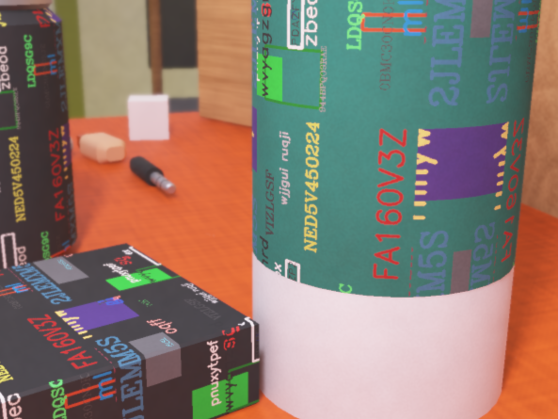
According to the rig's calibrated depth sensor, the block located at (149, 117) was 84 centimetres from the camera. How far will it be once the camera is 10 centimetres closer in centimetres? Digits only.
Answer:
74
